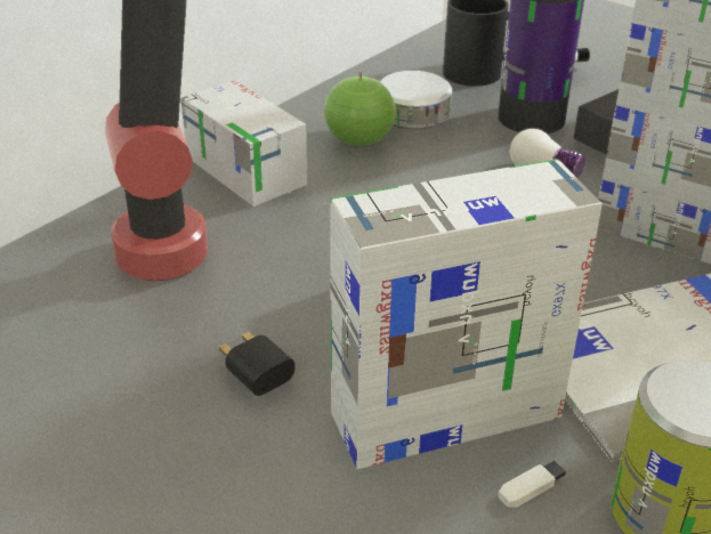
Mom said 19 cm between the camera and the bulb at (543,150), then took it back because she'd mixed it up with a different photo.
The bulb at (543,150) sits 97.4 cm from the camera.
